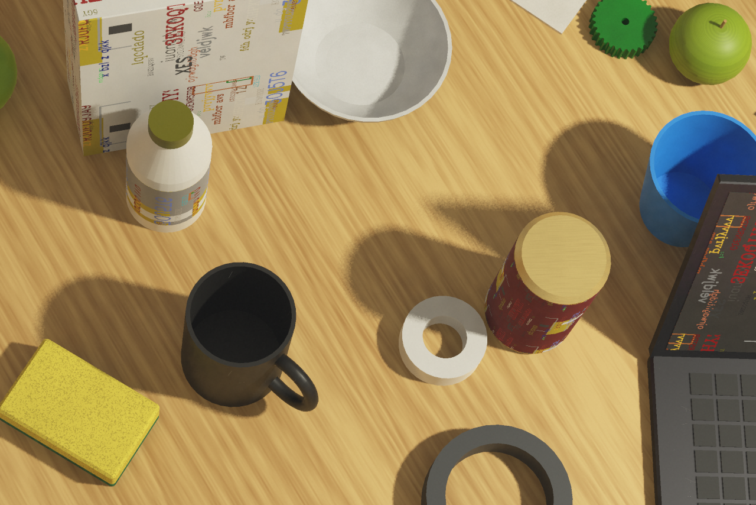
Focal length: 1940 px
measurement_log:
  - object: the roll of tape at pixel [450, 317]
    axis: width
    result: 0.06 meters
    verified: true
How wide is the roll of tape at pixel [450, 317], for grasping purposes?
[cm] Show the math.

Real size = 6.0 cm (given)
So the width is 6.0 cm.
